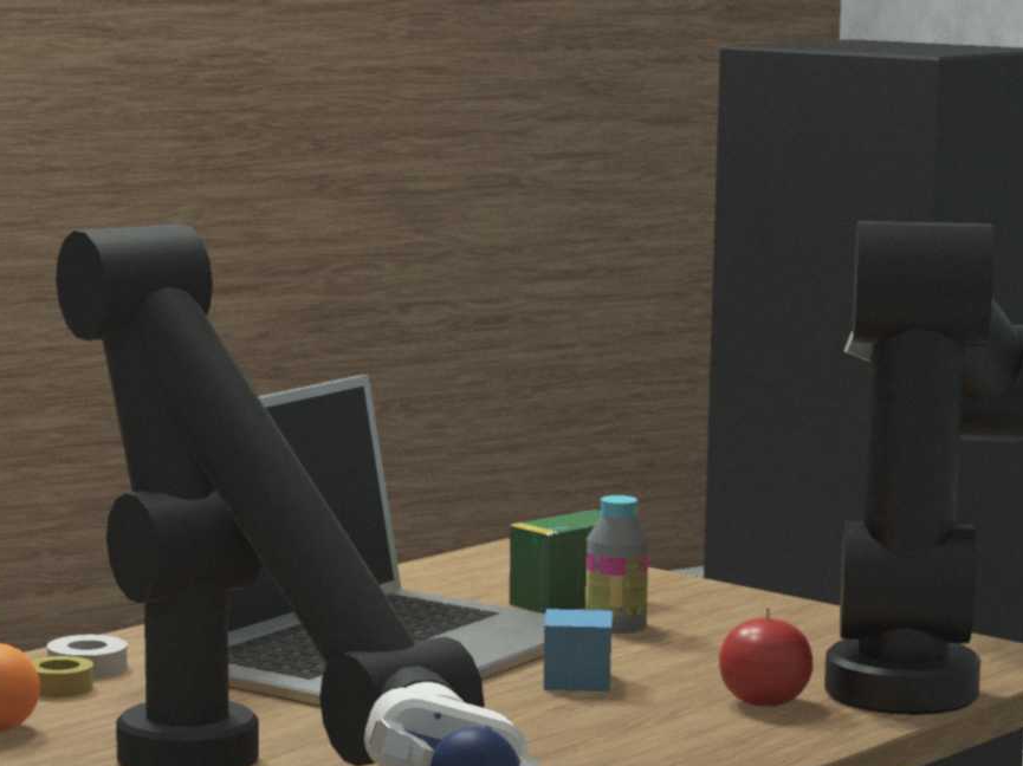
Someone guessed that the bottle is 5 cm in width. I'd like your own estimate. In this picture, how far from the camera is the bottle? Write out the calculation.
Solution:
Physical size ≈ 5.1 cm
Edges: (586, 563), (647, 565)
Apparent size = √((647 − 586)² + (565 − 563)²) = 61 px
Focal length ≈ 2850 px
Depth = focal length × physical size / apparent size = 2850 × 5.1 / 61 = 238.3 cm
